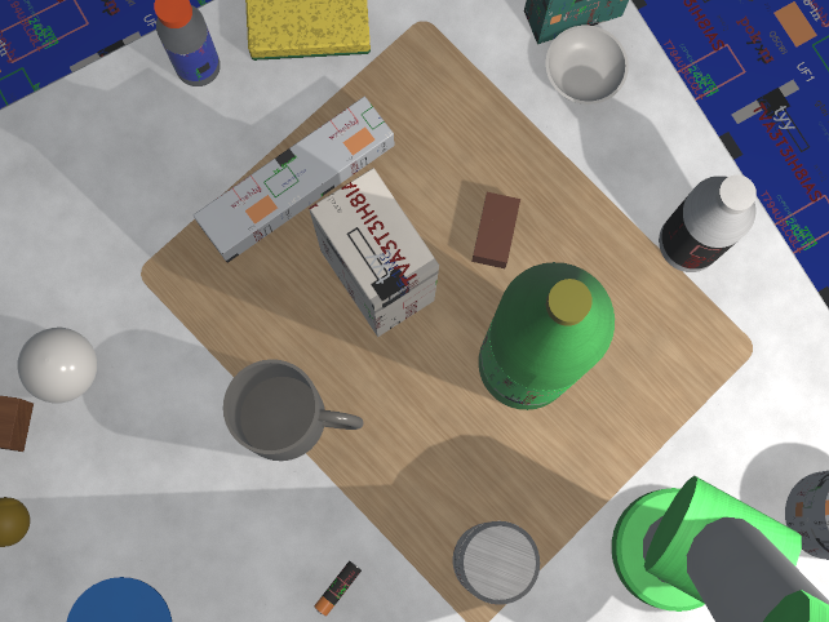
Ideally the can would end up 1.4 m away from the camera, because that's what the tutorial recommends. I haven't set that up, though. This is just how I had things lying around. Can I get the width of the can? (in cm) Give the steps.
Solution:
Depth ≈ 100.7 cm
Edges: (466, 531), (527, 592)
Apparent size = sqrt((527 - 466)^2 + (592 - 531)^2) = 86 px
Focal length ≈ 1260 px
Physical size = depth * apparent size / focal length = 100.7 * 86 / 1260 = 6.9 cm
